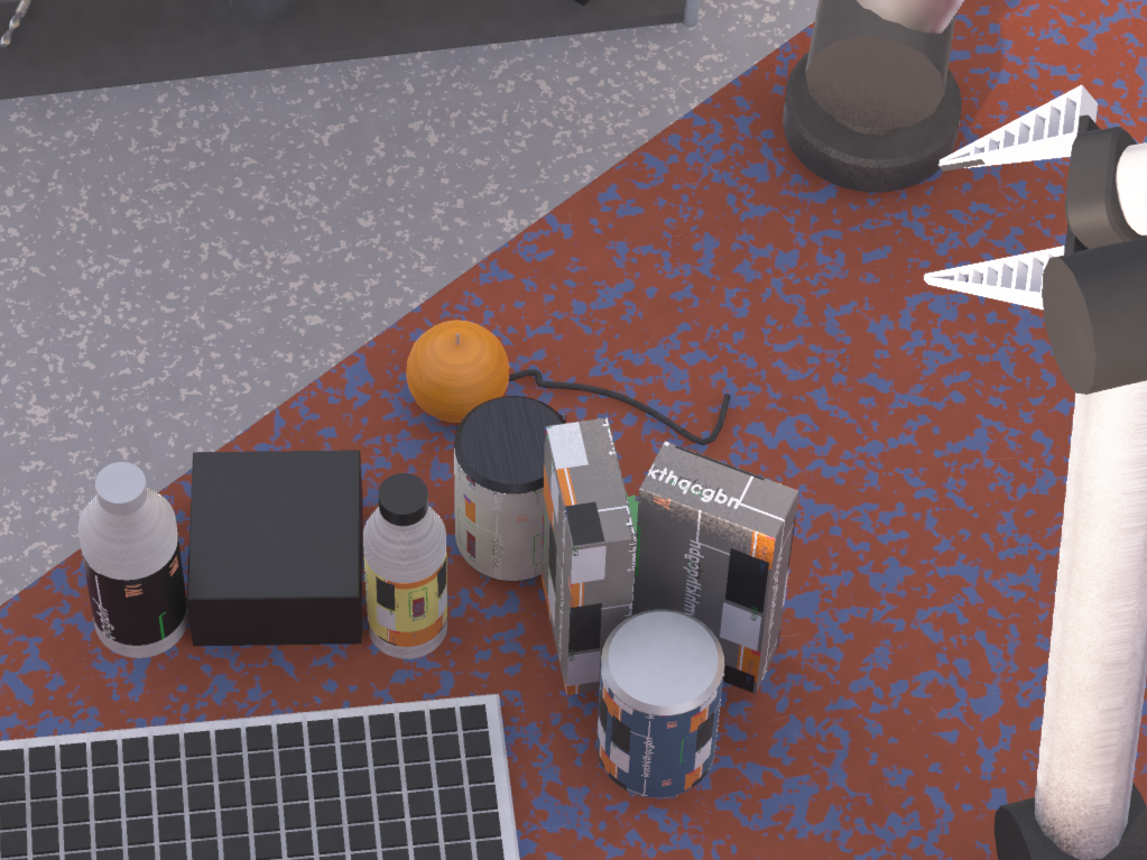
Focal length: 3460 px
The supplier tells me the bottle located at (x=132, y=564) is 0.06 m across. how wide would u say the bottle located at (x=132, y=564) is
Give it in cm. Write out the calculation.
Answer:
Real span = 6.0 cm (your figure)
So the width is 6.0 cm.
